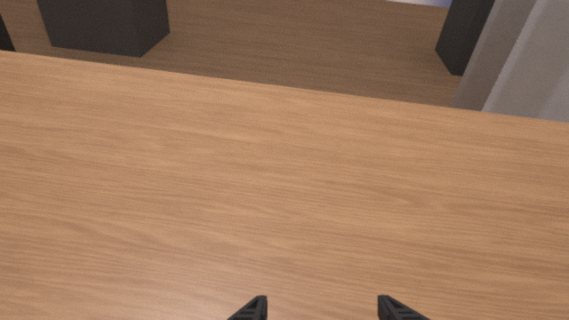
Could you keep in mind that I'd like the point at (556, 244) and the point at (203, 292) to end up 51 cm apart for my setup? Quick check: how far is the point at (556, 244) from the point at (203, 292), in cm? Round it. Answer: 23 cm.
